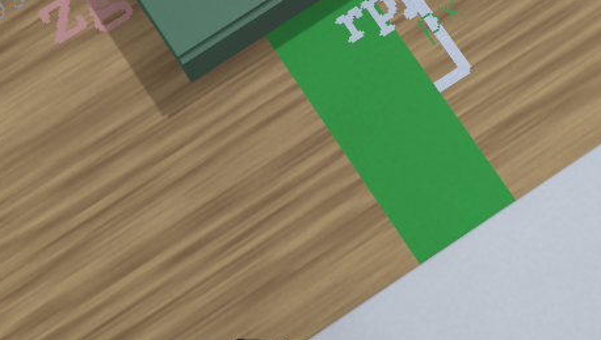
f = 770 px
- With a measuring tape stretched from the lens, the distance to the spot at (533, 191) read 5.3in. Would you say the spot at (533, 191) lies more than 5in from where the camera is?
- yes
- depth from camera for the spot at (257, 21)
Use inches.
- 5.1in
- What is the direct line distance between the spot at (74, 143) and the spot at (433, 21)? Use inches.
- 2.7in
